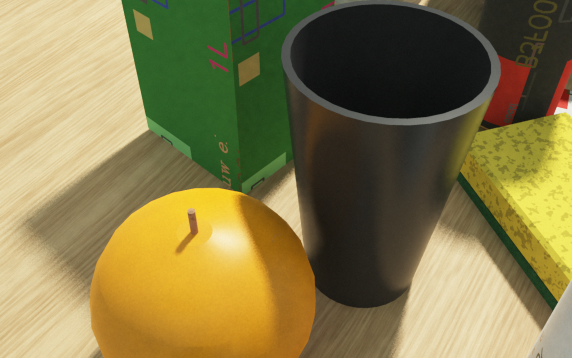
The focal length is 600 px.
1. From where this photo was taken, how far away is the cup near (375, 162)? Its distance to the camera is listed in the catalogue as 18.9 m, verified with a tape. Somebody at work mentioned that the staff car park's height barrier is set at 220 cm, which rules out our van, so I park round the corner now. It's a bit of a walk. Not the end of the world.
That 18.9 m doesn't fit this picture. I'd estimate 18.9 cm.
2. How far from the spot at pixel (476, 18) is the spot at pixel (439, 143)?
~28.2 cm
